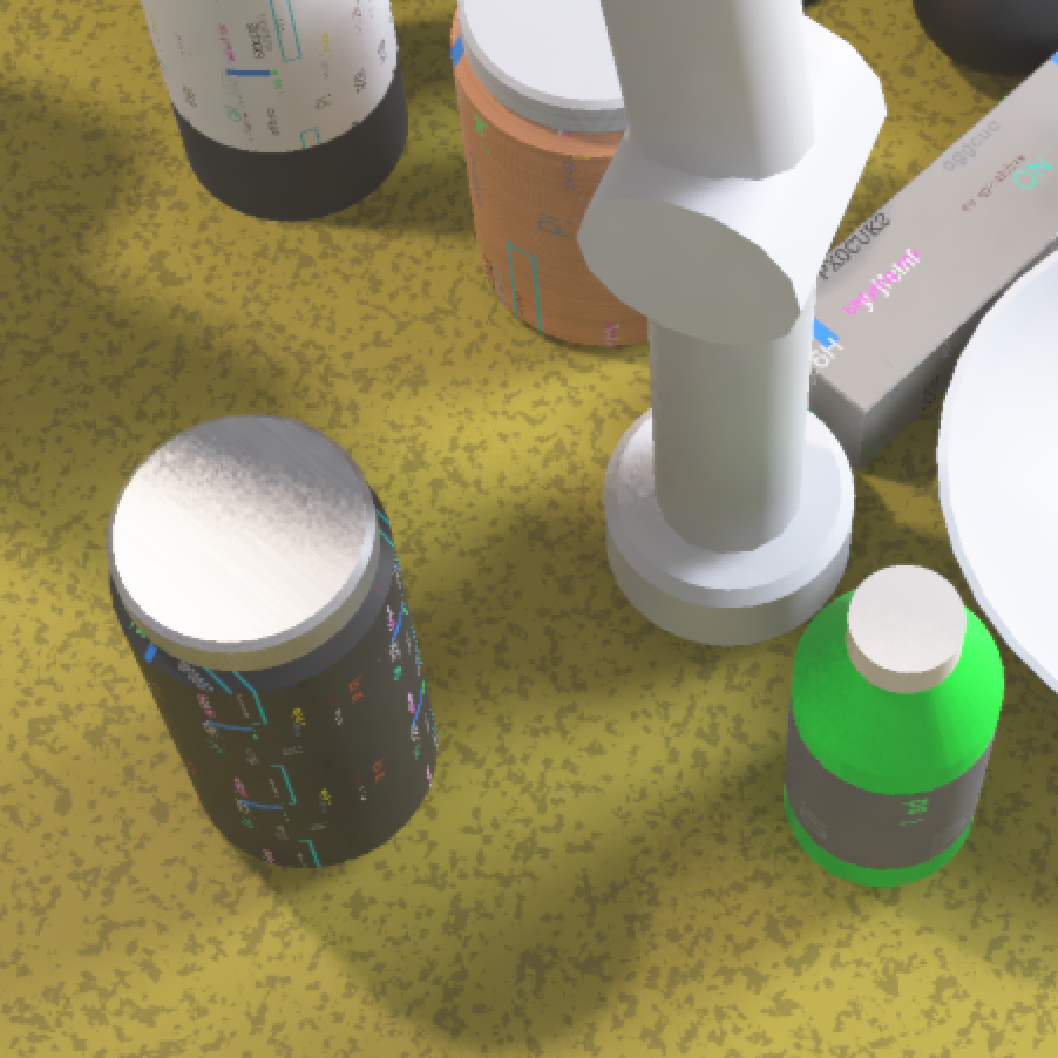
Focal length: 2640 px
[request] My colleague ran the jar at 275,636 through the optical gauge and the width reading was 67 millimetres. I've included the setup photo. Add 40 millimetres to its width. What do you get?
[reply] 107 millimetres.
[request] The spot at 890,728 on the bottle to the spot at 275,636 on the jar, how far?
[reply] 160 millimetres.
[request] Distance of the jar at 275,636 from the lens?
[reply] 634 millimetres.
